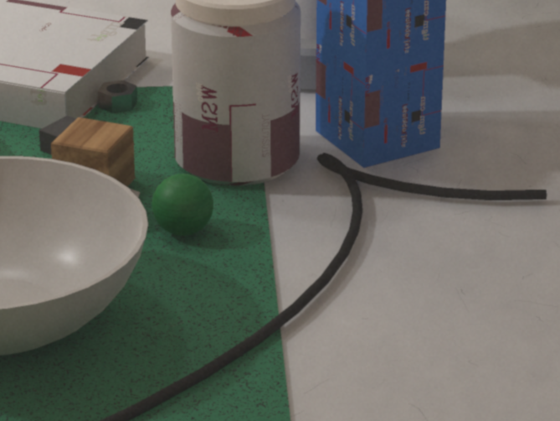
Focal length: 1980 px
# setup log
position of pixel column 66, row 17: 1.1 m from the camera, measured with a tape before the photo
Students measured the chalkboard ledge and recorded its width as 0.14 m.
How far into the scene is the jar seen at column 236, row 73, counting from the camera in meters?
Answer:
The z-distance from the camera to the jar seen at column 236, row 73 is 0.94 meters.
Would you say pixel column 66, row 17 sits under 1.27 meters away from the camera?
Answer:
yes
